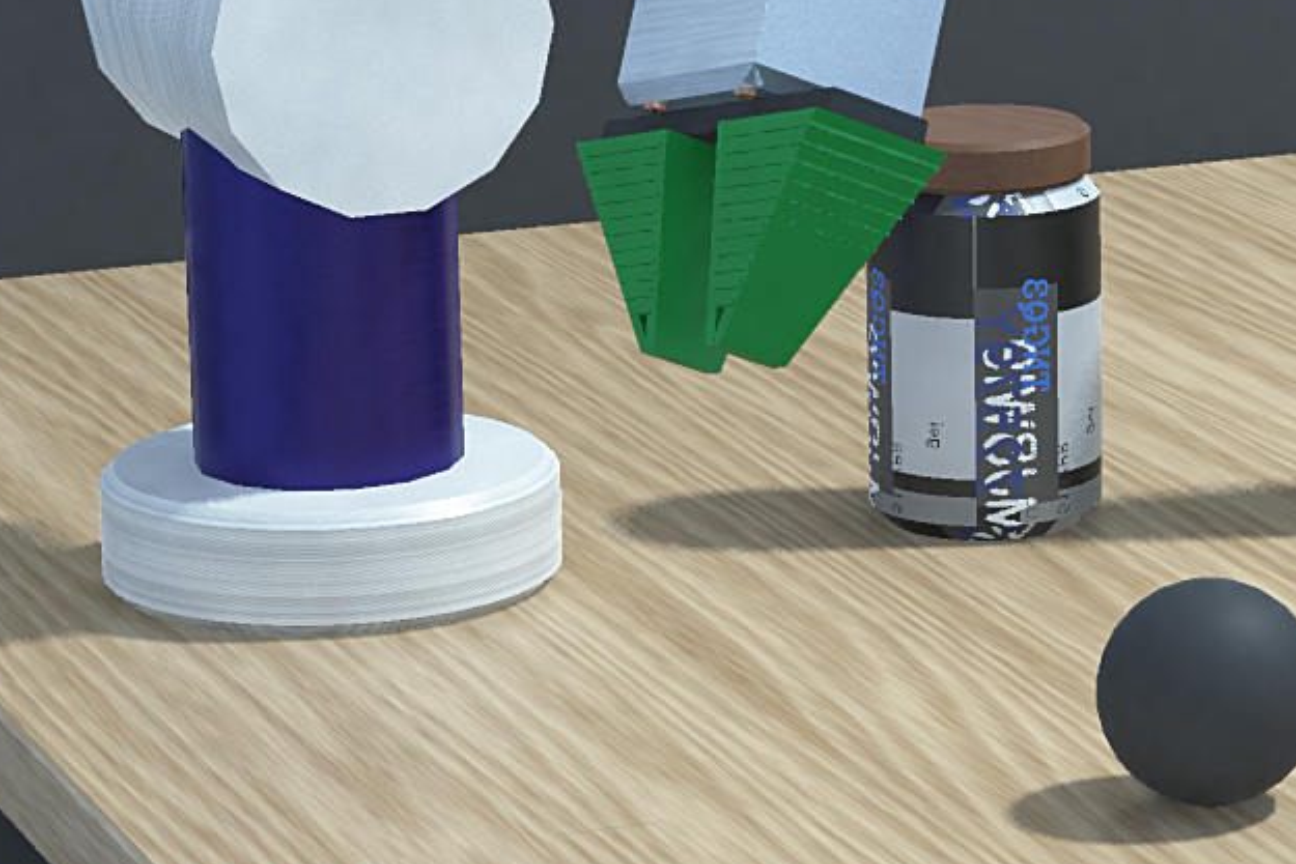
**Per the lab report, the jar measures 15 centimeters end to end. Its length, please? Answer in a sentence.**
Along its longest axis, the jar measures 15 centimeters.

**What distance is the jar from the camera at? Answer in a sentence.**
The range from the camera to the jar is 215 centimeters.

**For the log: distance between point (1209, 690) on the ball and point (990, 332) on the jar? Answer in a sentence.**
As the crow flies, point (1209, 690) on the ball to point (990, 332) on the jar is 33 centimeters.

